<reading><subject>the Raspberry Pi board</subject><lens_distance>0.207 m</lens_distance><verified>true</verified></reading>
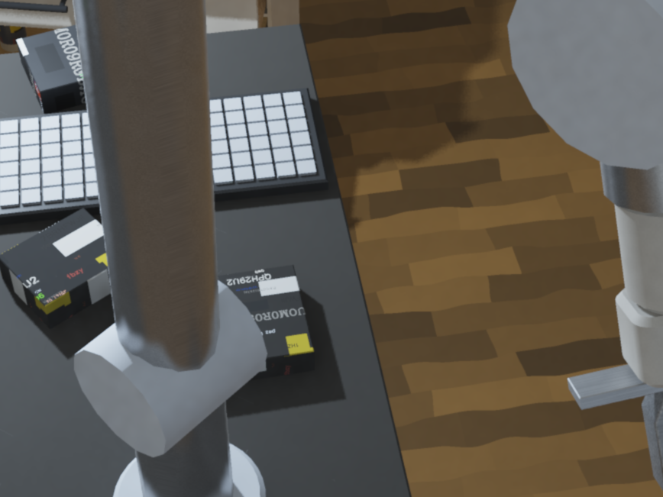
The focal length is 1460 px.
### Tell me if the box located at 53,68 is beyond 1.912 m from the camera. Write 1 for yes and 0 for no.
0

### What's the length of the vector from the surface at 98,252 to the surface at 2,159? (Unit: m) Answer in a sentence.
From the surface at 98,252 to the surface at 2,159 it is 0.165 m.

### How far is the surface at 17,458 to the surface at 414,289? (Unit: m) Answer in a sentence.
The Euclidean distance from the surface at 17,458 to the surface at 414,289 measures 1.392 m.

